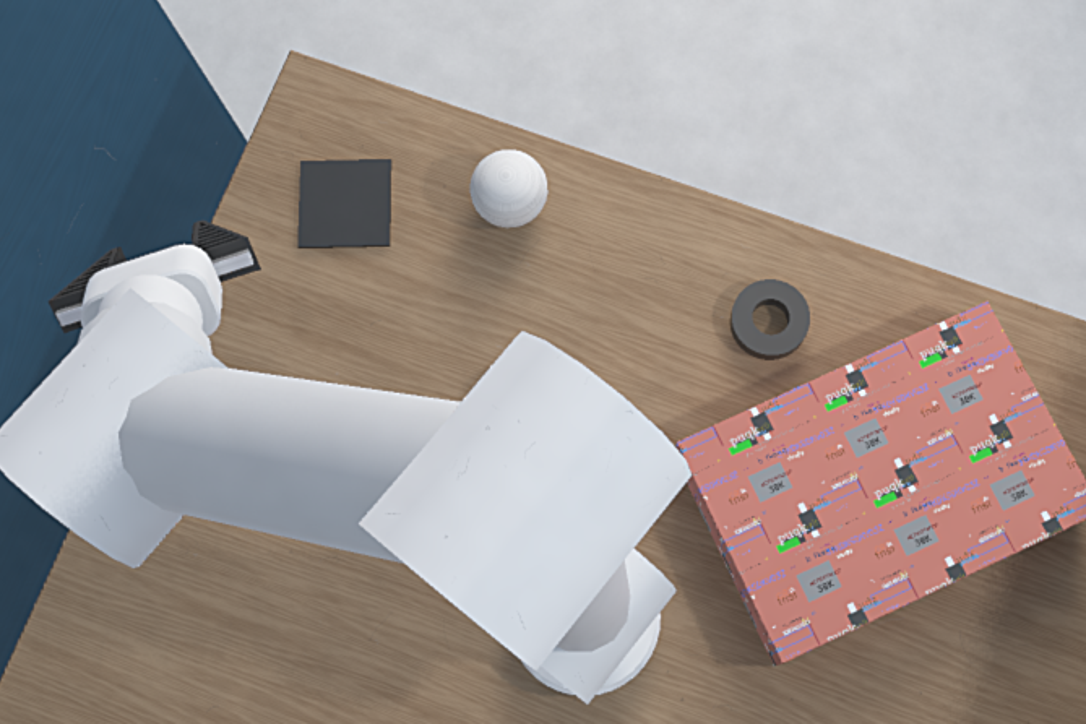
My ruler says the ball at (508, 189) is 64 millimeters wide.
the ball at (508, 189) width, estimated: 64 millimeters
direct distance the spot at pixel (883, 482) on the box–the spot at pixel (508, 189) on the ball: 397 millimeters
